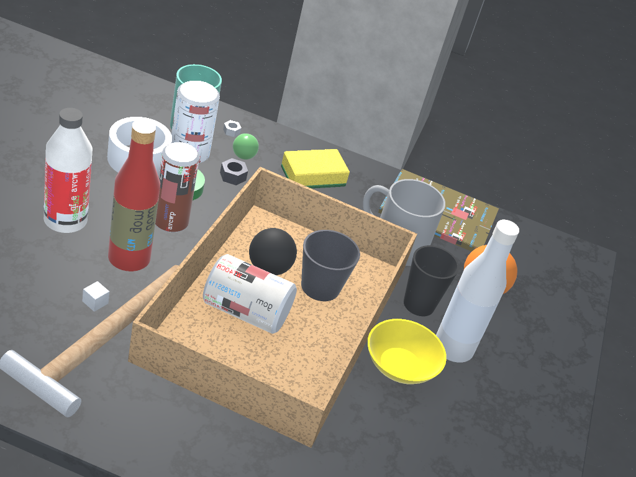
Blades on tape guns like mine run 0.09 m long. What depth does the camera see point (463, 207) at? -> around 1.62 m
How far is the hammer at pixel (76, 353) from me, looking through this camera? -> around 1.22 m
